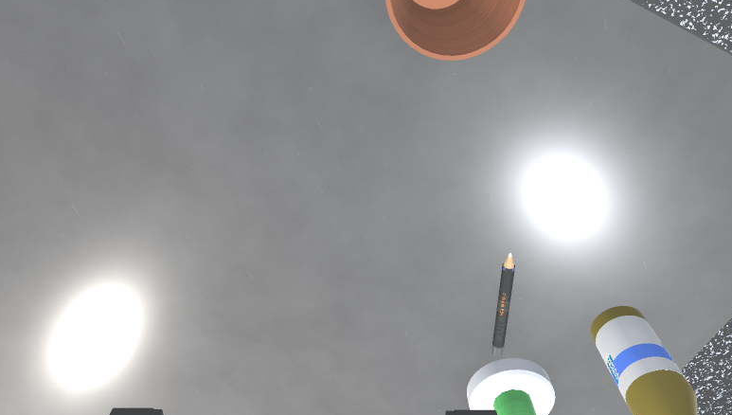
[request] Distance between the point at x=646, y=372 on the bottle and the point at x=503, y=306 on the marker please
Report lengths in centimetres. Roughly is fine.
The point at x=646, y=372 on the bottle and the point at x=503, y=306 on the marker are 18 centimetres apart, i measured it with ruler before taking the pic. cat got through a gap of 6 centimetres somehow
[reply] 18 centimetres
